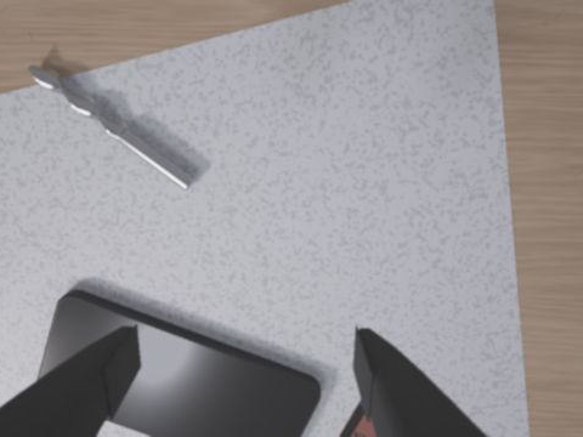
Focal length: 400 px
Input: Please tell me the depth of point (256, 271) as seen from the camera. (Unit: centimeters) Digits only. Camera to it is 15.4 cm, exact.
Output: 15.4
